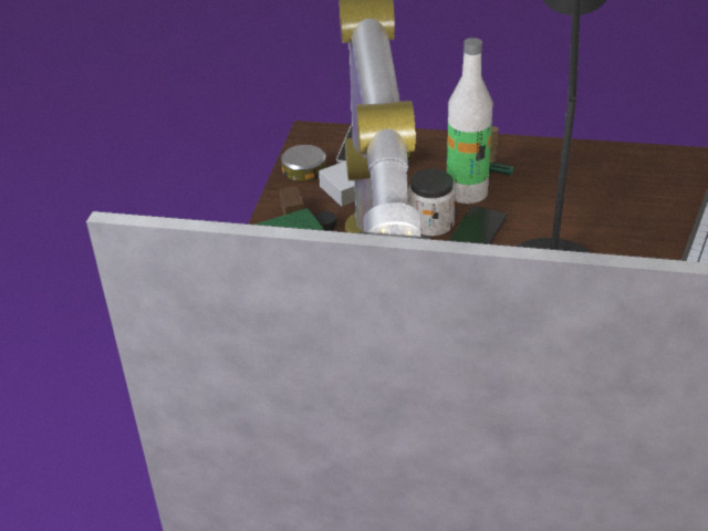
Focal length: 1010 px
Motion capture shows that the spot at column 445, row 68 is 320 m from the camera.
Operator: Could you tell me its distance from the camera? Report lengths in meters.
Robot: Roughly 4.25 m. The 320 m figure must have the wrong number or unit.
